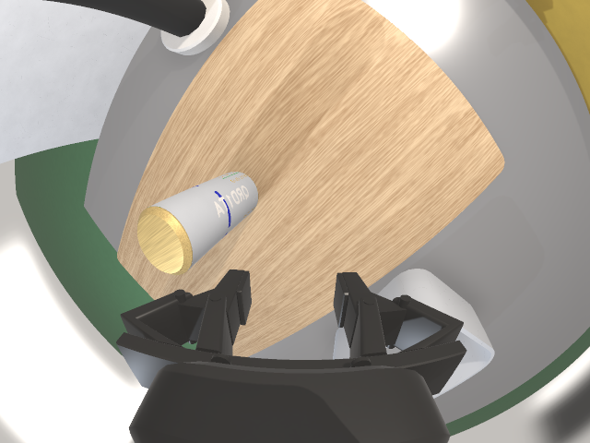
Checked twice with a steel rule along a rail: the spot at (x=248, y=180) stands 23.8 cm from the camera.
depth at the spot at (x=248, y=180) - 23.8 cm
